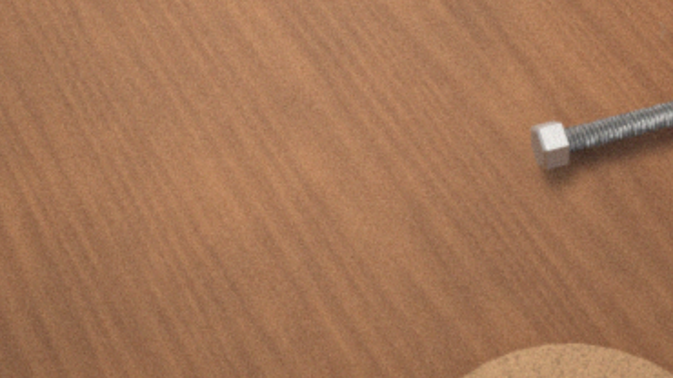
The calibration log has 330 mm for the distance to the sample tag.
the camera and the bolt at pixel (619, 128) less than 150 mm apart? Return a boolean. False
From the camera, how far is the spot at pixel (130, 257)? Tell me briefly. Somewhere near 207 mm.
